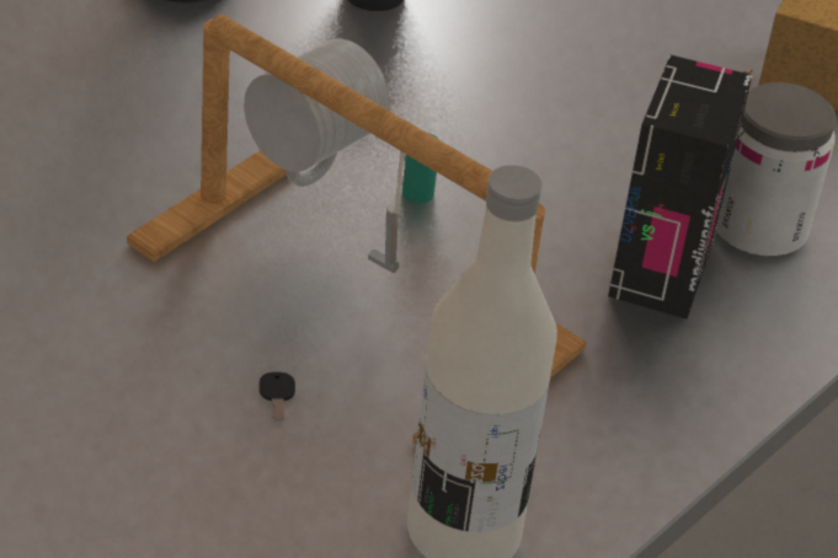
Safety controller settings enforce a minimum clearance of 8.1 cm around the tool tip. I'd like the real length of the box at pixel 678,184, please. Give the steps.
Distance from the camera ~ 143.5 cm
Opposite edges: (648, 307), (705, 63)
Size in pixels = sqrt((705 - 648)**2 + (307 - 63)**2) = 251 px
Focal length ~ 1950 px
Real size = distance from the camera * size in pixels / focal length = 143.5 * 251 / 1950 = 18.5 cm
